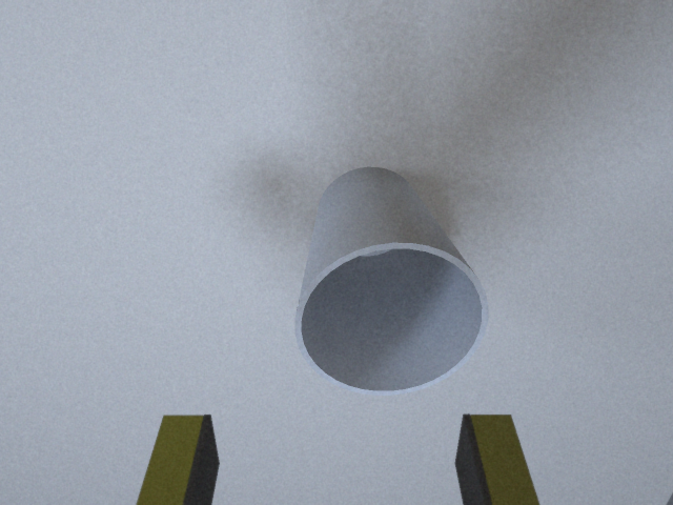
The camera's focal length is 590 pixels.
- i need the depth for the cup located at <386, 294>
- roughly 0.34 metres
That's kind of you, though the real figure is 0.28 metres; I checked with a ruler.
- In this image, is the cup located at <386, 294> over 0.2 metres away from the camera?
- yes
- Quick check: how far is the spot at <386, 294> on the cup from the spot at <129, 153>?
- roughly 0.14 metres
